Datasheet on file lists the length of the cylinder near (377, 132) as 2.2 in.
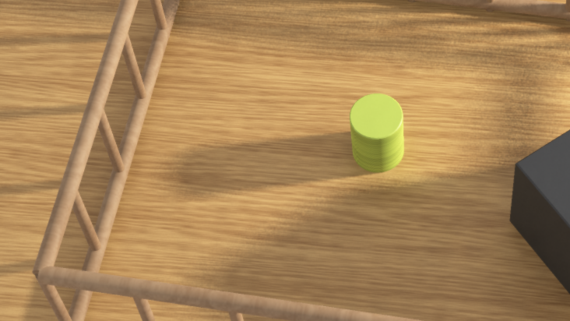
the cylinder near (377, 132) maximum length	2.2 in
